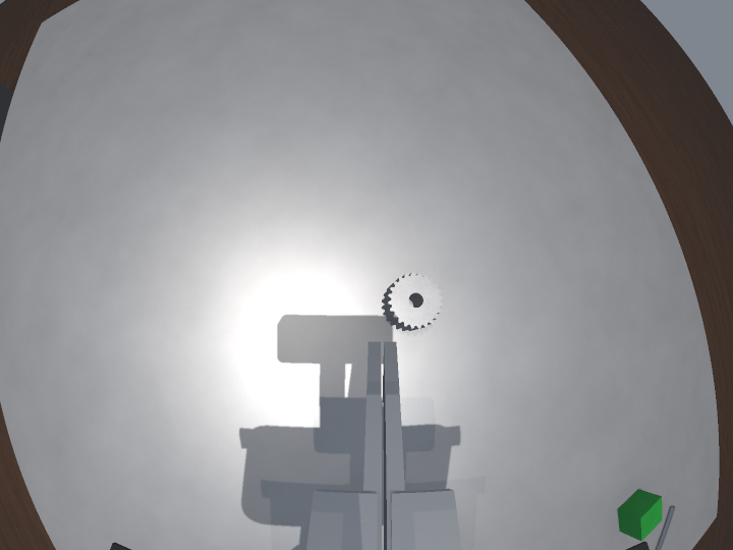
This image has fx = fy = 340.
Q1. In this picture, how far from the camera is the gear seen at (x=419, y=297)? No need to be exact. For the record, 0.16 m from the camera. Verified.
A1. 0.16 m

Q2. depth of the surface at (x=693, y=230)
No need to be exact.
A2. 1.05 m

